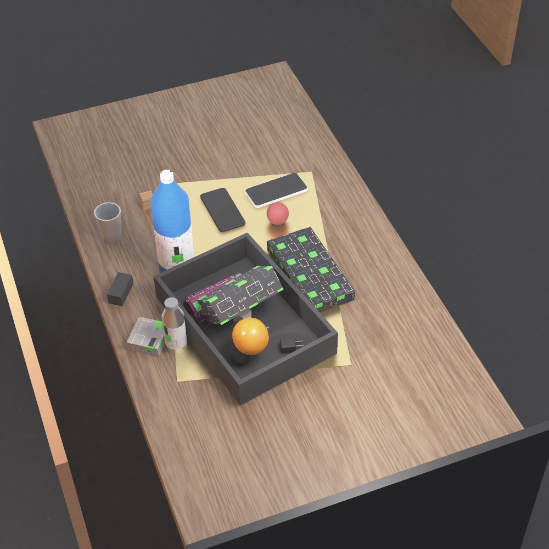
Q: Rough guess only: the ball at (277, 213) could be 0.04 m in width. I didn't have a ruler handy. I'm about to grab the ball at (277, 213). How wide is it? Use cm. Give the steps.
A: Depth ≈ 271.9 cm
Edge pixels: (267, 213), (288, 213)
Span in pixels = 288 - 267 = 21 px
Focal length ≈ 1080 px
True span = depth * span in pixels / focal length = 271.9 * 21 / 1080 = 5.3 cm
